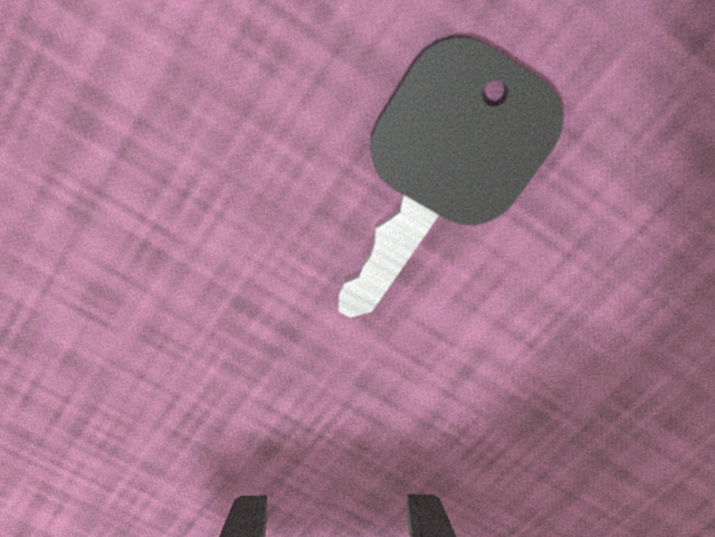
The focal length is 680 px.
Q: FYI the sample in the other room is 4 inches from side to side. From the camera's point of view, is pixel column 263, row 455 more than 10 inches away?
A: No.
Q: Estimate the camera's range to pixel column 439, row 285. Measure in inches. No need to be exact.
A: Close to 5 inches.
